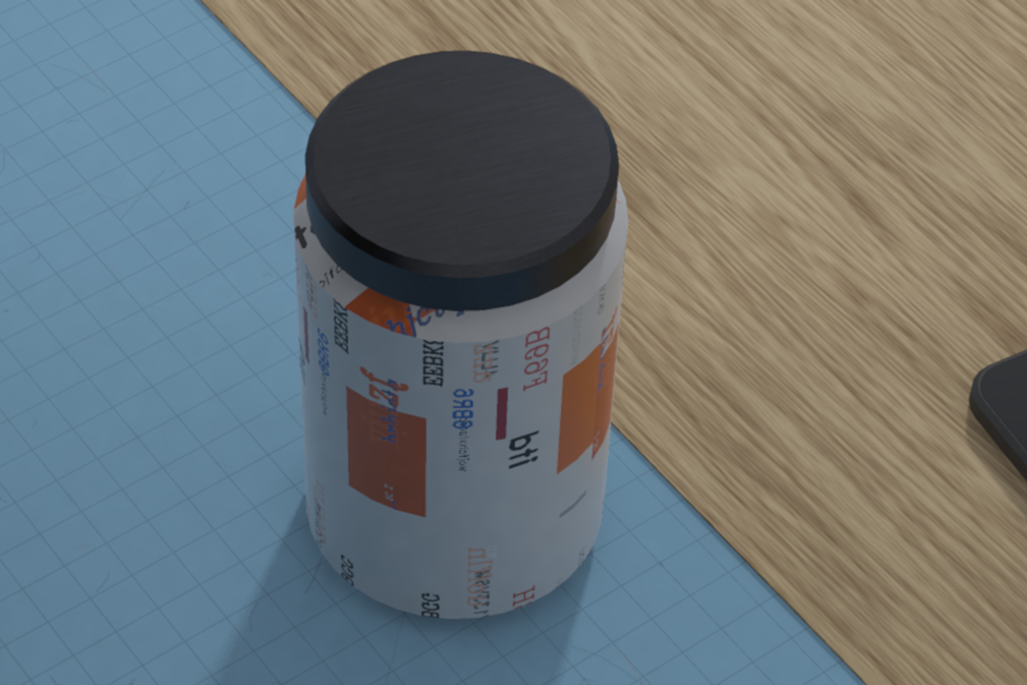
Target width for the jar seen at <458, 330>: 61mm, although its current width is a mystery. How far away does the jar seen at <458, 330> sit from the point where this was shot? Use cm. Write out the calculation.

True size ≈ 7.4 cm
Edges: (299, 339), (618, 329)
Apparent size = √((618 - 299)² + (339 - 329)²) = 319 px
Focal length ≈ 2900 px
Depth = focal length × true size / apparent size = 2900 × 7.4 / 319 = 67.3 cm
